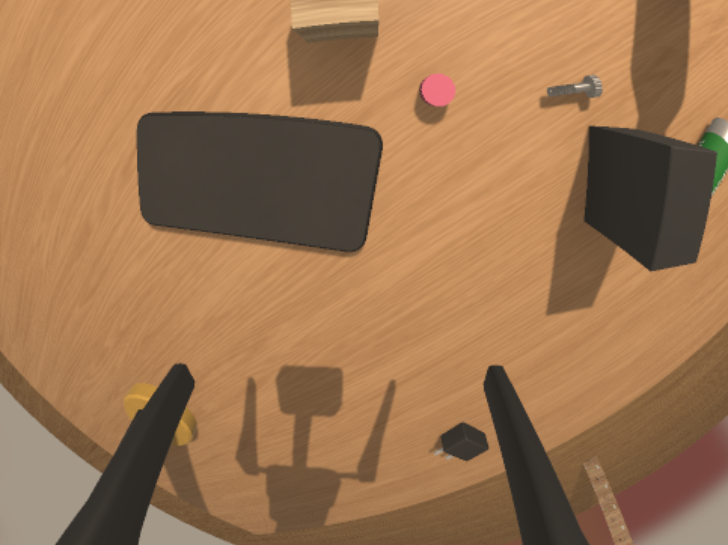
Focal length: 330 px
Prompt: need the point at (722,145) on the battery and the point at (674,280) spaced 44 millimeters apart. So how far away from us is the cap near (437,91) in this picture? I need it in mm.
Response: about 154 millimeters

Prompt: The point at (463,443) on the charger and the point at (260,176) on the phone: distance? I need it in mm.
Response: about 285 millimeters

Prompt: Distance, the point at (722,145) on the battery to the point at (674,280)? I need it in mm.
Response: about 137 millimeters

